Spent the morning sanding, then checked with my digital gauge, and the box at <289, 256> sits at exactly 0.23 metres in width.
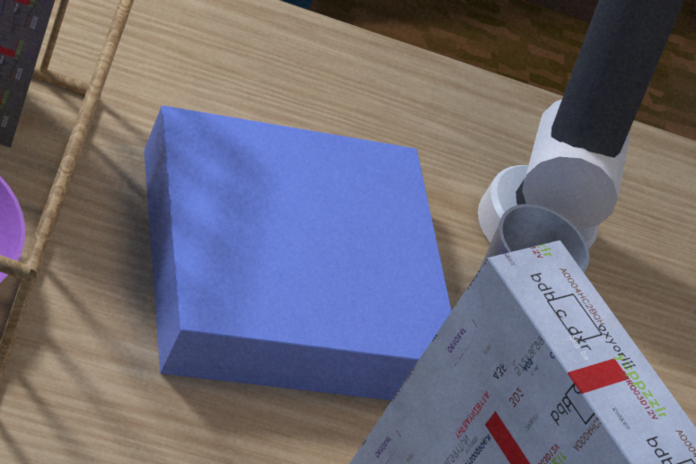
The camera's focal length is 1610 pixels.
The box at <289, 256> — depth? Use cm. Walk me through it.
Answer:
Real size = 23.0 cm (as stated)
Endpoints: (150, 238), (442, 272)
Size in pixels = sqrt((442 - 150)^2 + (272 - 238)^2) = 294 px
Distance = focal length * real size / size in pixels = 1610 * 23.0 / 294 = 126.0 cm
